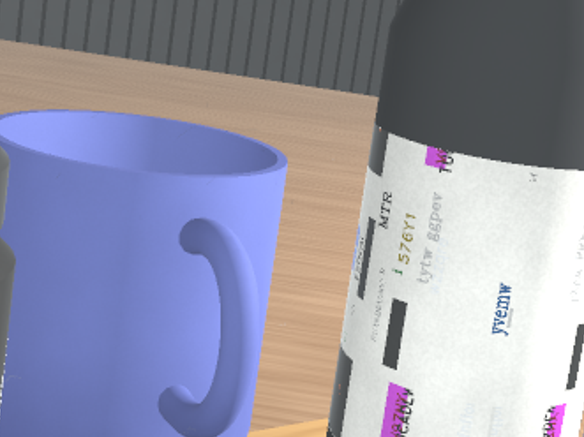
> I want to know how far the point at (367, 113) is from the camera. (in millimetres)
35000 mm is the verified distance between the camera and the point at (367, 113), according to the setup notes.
I think there's been a mix-up: it looks like 1108 mm, not 35000 mm.
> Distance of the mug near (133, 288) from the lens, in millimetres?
361 mm
